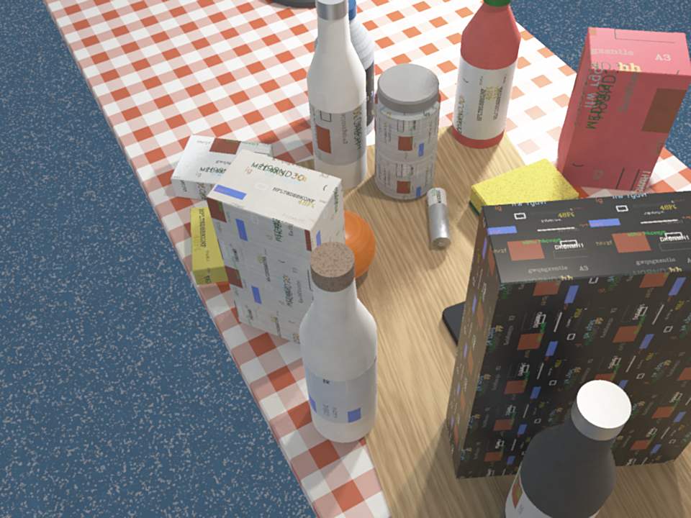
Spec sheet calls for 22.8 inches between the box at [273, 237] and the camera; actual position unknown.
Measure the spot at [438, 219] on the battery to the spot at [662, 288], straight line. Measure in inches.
14.9 inches
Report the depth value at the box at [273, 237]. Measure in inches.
23.6 inches
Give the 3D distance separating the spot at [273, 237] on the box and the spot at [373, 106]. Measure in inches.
13.3 inches
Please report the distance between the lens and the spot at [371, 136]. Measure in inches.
35.5 inches
